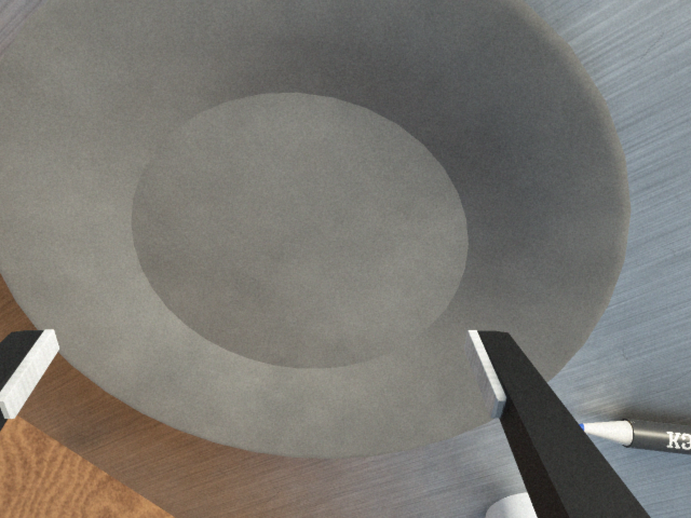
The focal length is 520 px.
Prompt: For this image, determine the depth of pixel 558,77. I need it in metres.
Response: ~0.15 m

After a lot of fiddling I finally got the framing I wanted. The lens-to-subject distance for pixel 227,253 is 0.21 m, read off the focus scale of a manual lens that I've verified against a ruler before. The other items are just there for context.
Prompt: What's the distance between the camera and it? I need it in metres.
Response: 0.21 m

